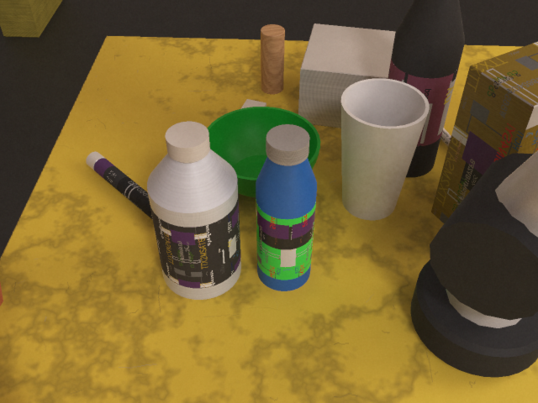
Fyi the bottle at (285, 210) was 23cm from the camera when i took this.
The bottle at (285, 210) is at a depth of 23cm.
